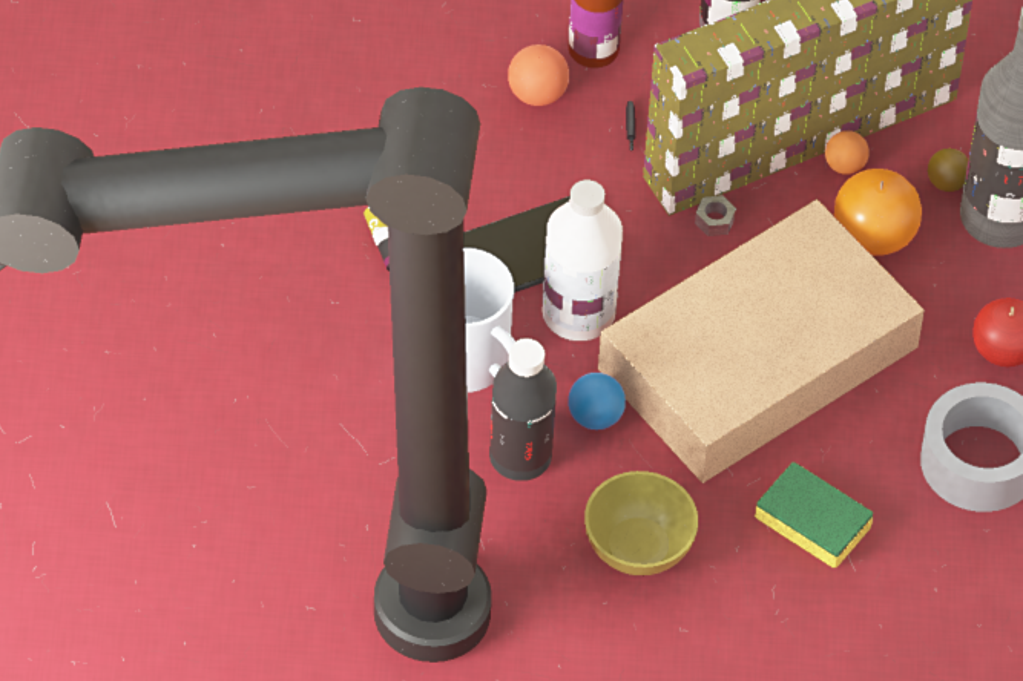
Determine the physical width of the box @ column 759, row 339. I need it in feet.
~0.5 ft
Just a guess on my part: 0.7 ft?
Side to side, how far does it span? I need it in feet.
~0.5 ft
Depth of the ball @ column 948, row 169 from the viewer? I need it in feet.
~15.9 ft
